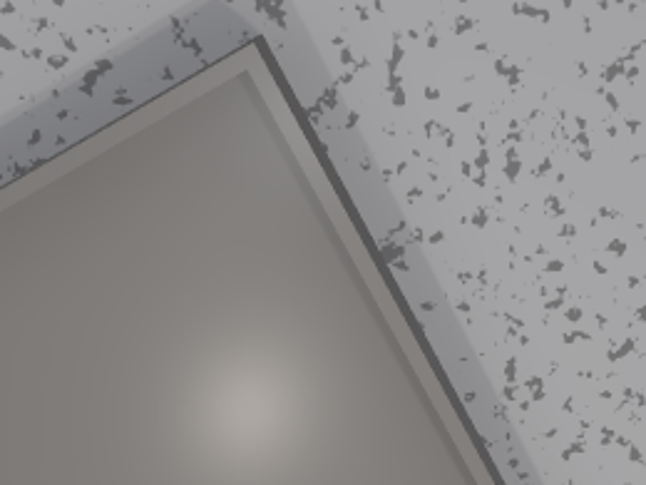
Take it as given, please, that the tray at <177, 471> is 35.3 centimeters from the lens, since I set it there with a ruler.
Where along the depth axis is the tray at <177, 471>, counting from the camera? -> The camera is 35.3 centimeters from the tray at <177, 471>.
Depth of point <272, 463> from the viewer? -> That's 35.1 centimeters.
